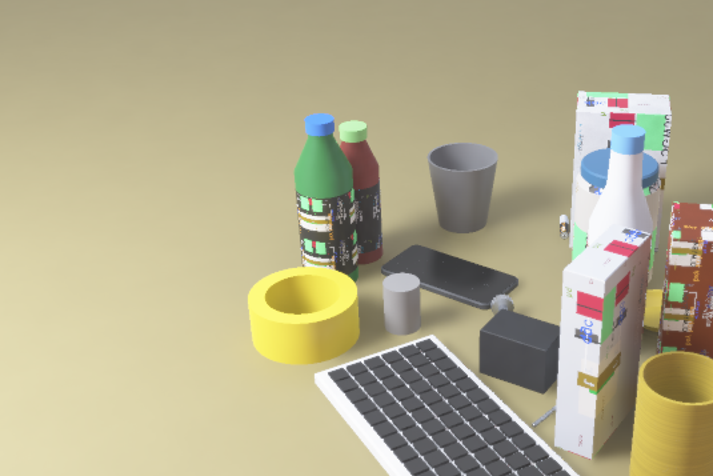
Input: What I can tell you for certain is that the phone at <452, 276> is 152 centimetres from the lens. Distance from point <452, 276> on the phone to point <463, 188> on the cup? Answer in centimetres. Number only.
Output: 15.8
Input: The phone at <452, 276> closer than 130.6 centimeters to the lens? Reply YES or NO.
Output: NO.
